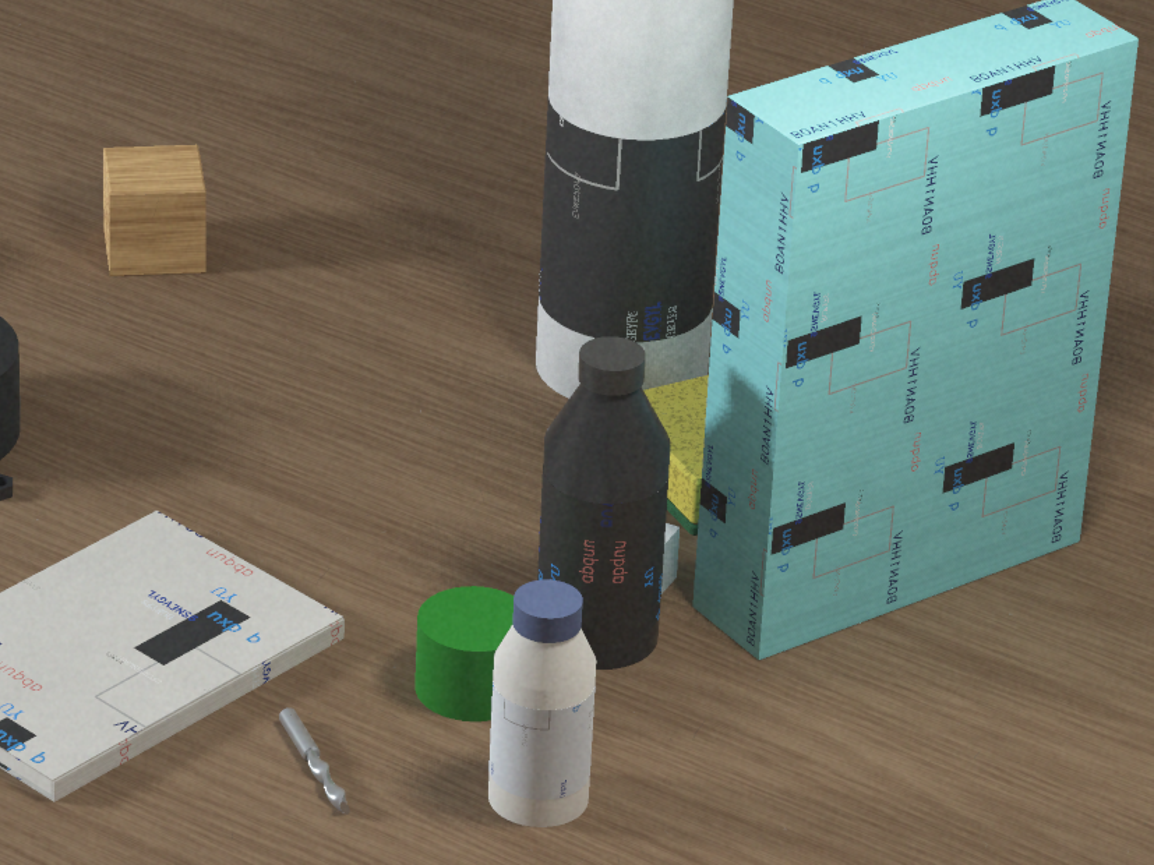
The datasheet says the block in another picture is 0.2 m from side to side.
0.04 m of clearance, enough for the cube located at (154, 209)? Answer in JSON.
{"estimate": false}
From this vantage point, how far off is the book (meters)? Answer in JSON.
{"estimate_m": 2.27}
